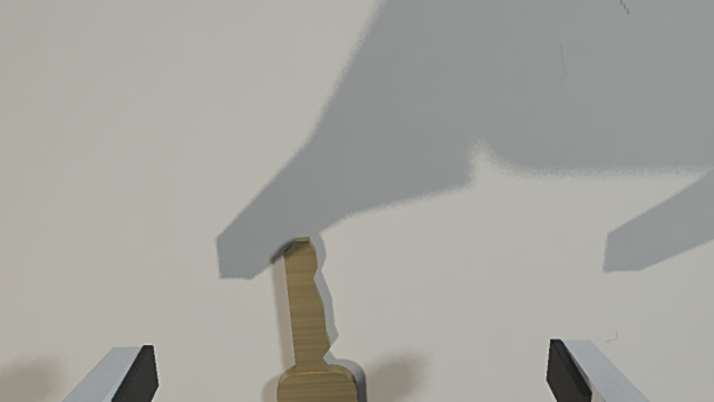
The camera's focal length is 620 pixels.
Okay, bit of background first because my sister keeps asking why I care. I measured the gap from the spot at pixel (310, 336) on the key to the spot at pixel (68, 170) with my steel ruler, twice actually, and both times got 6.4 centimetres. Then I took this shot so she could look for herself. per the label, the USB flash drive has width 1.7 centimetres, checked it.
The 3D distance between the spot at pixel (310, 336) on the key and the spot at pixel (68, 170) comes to 6.4 centimetres.
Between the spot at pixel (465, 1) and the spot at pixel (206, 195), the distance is 6.7 centimetres.
